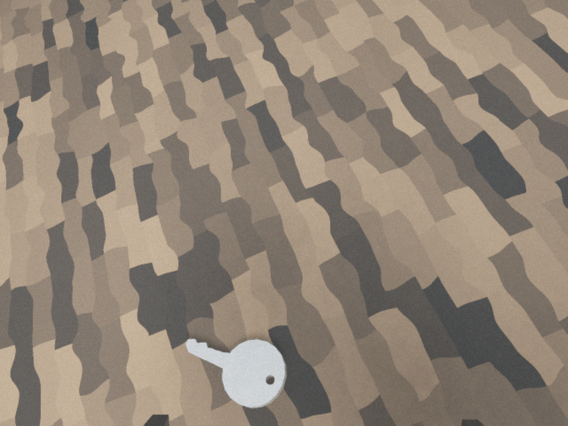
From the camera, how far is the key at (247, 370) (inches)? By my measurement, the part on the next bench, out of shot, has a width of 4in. 7.7
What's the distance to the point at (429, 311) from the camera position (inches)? 7.7
